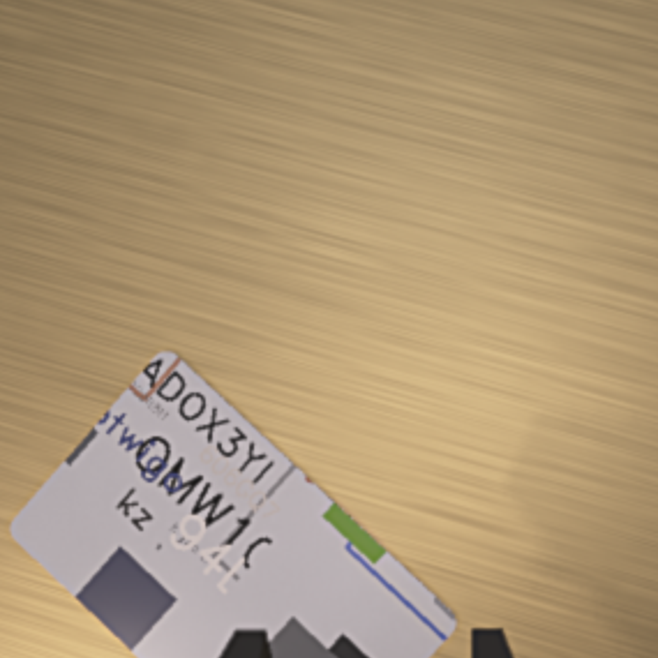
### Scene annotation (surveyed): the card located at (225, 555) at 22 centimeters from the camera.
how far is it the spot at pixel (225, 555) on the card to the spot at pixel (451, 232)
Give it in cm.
10.2 centimeters.

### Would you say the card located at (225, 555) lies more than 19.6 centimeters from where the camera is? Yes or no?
Yes.

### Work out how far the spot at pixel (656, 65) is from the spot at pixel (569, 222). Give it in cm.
4.4 centimeters.

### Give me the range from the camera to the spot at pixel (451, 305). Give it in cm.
21.6 centimeters.

